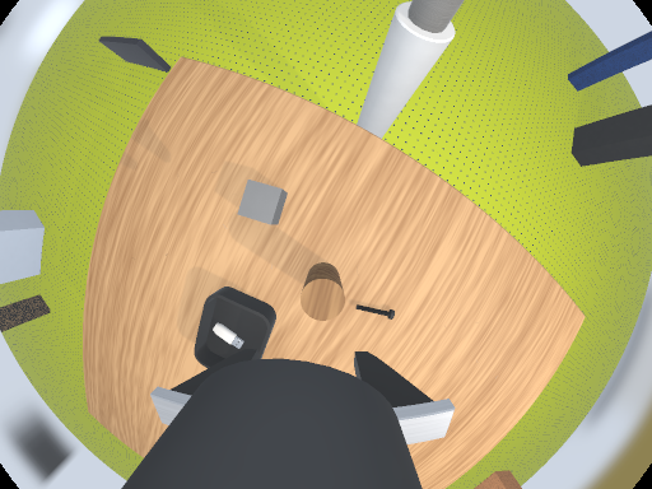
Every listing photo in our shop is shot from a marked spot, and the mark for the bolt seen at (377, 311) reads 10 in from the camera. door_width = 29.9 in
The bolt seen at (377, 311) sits 10 in from the camera.
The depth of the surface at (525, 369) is 10.9 in.
